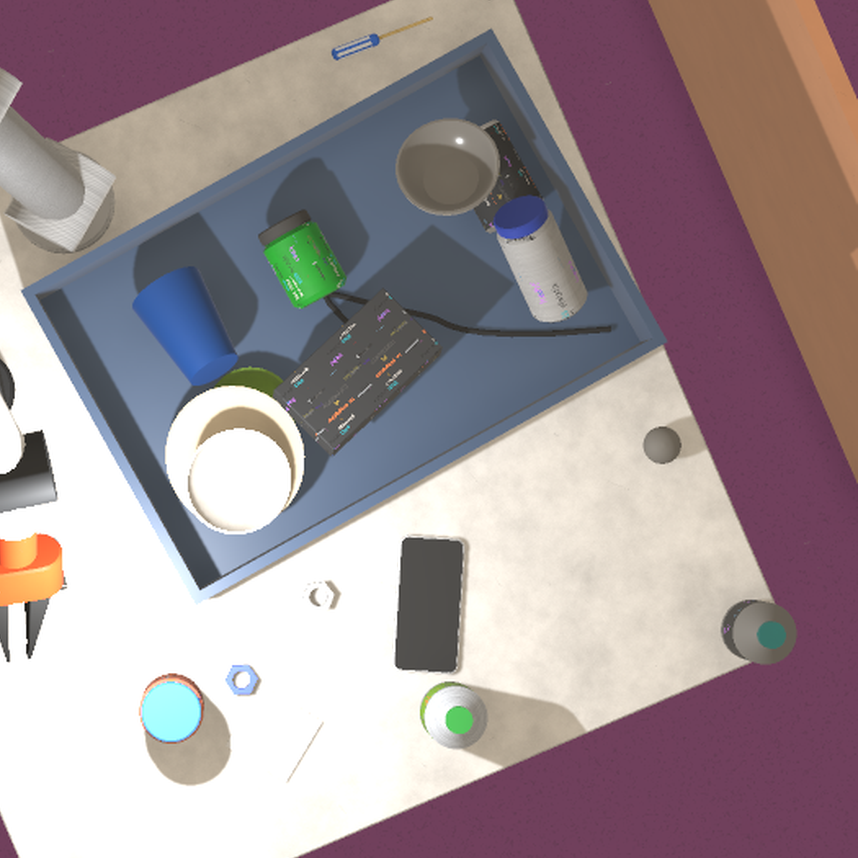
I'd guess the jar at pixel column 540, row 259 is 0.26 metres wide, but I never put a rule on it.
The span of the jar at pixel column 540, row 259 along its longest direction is 0.15 metres.
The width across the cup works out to 0.08 metres.
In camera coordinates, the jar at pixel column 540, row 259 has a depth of 4 metres.
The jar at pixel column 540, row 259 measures 0.06 metres across.
